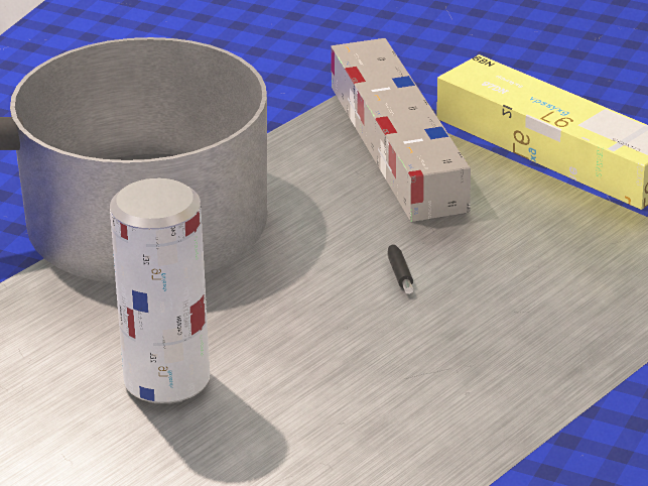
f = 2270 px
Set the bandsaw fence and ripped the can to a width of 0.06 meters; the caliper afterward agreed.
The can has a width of 0.06 meters.
